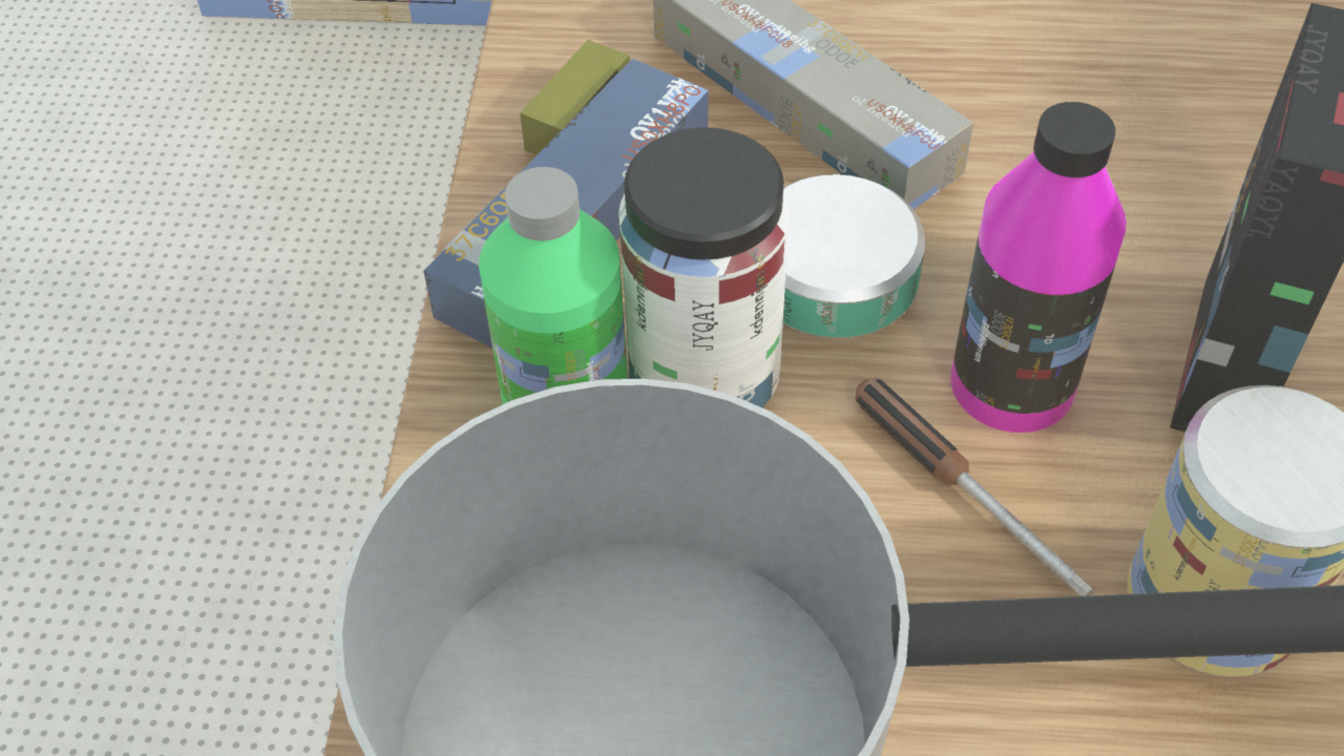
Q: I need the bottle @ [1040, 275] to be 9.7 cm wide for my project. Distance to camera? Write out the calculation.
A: Real span ~ 5.7 cm
Edges: (976, 246), (1108, 285)
Span in the image = sqrt((1108 - 976)**2 + (285 - 246)**2) = 138 px
Focal length ~ 1560 px
Distance = focal length * real span / span in the image = 1560 * 5.7 / 138 = 64.4 cm
